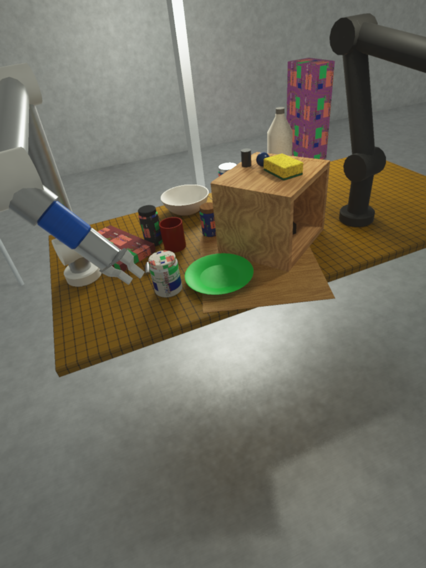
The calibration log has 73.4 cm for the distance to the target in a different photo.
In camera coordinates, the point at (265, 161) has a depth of 100.6 cm.
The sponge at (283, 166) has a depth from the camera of 94.8 cm.
